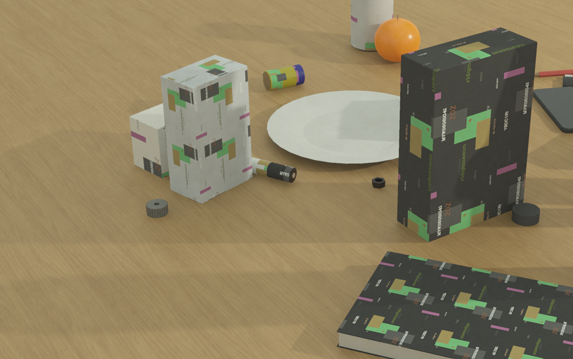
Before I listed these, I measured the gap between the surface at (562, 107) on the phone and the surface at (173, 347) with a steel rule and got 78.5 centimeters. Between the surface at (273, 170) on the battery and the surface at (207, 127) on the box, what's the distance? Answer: Roughly 12.8 centimeters
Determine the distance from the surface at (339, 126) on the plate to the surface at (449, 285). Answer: Roughly 46.3 centimeters
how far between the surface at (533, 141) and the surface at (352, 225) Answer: Roughly 35.5 centimeters
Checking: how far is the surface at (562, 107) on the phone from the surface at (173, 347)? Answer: 78.5 centimeters
